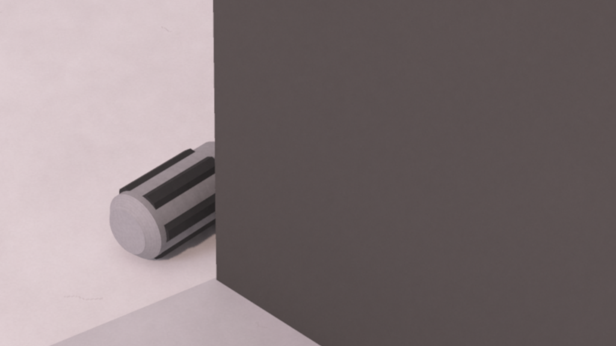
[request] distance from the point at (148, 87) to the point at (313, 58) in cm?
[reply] Around 15.6 centimeters.
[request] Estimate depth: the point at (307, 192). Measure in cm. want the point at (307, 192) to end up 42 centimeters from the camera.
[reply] Around 40.3 centimeters.
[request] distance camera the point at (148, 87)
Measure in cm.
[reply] Around 52.8 centimeters.
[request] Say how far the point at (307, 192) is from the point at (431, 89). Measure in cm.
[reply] Around 5.7 centimeters.
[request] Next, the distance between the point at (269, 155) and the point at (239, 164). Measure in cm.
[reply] Around 1.3 centimeters.
